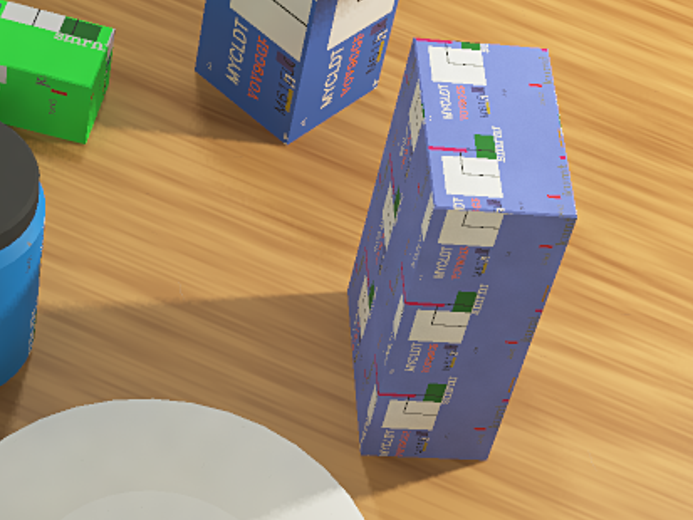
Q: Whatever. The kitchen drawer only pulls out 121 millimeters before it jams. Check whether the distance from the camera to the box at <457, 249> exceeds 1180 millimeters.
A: Nope.
